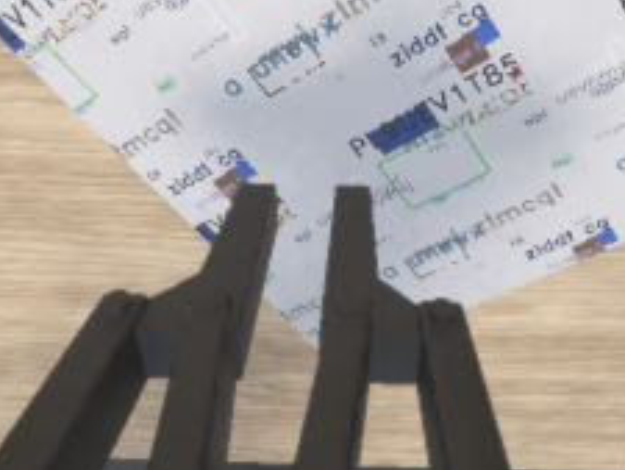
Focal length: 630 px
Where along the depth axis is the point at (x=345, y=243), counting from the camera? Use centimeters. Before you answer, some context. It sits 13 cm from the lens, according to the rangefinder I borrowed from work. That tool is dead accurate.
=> 13
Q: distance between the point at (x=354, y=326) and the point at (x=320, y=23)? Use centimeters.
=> 16.5
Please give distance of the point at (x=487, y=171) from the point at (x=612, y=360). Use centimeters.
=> 15.1
